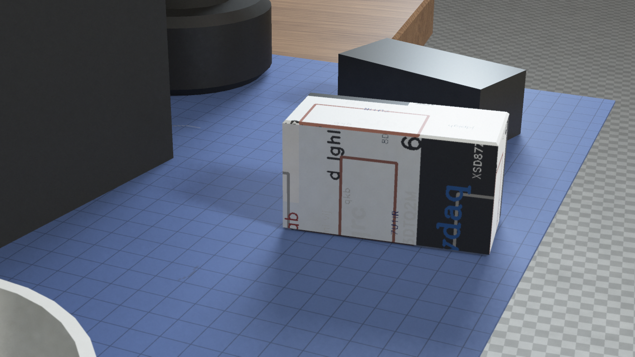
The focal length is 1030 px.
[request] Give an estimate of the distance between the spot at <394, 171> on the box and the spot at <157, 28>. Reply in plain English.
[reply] A string stretched from the spot at <394, 171> on the box to the spot at <157, 28> would measure 10.5 cm.
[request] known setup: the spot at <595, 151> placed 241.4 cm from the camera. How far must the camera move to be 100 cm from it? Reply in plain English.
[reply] It works out to 141.4 cm.
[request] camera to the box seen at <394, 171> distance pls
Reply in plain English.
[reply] The distance from the camera to the box seen at <394, 171> is 31 cm.
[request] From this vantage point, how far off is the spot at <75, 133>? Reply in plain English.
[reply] The distance between the lens and the spot at <75, 133> is 33.4 cm.
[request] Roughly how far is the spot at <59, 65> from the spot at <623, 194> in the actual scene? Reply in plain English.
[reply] The straight-line distance between the spot at <59, 65> and the spot at <623, 194> is 201 cm.
